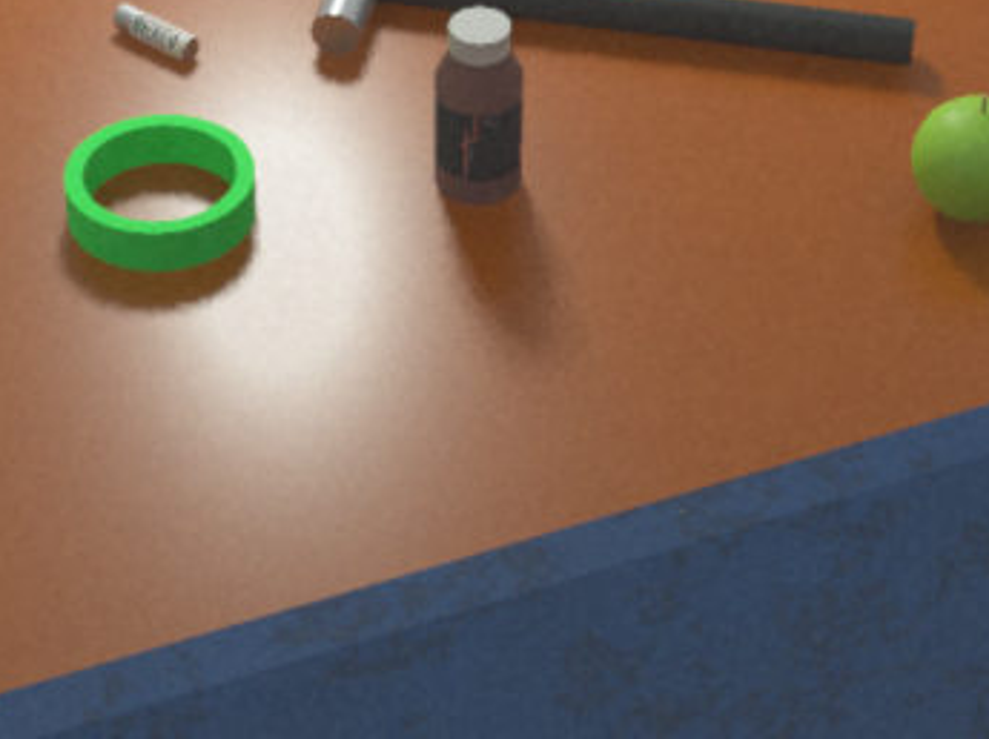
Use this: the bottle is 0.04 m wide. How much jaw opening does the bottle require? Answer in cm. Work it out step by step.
Physical size ≈ 4.0 cm (given)
So the width is 4.0 cm.
